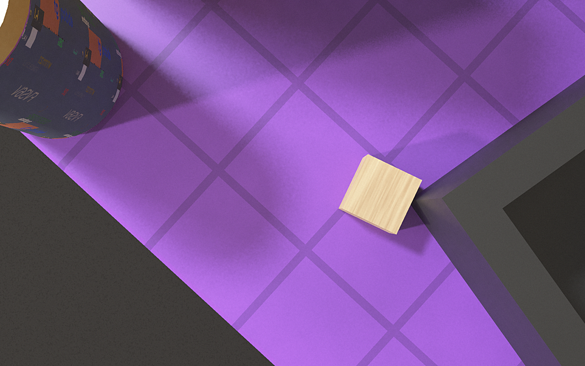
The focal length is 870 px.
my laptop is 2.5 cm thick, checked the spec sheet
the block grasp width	2.4 cm
